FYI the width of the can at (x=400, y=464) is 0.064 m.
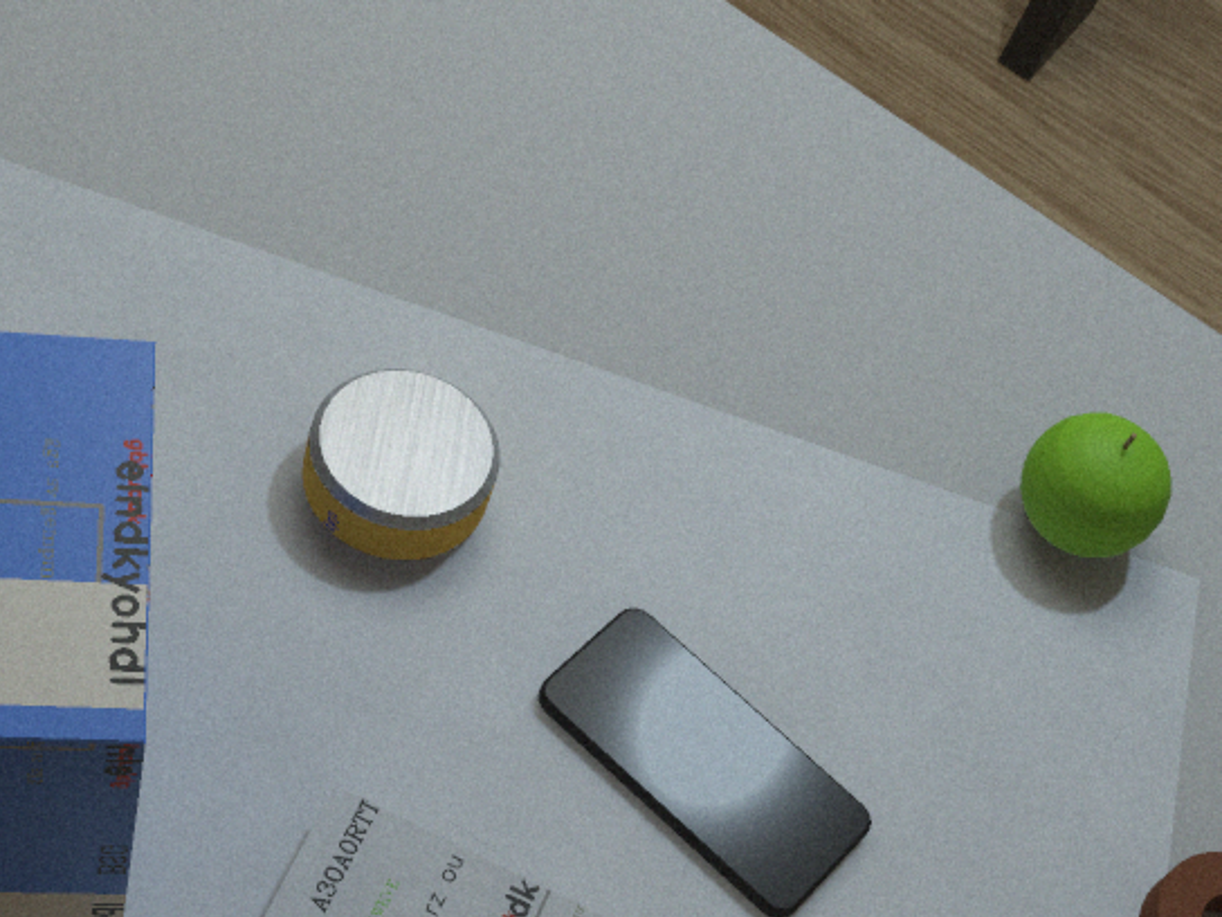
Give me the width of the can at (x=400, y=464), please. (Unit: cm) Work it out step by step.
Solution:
Actual span = 6.4 cm (given)
There's nothing to calculate: the width is 6.4 cm.
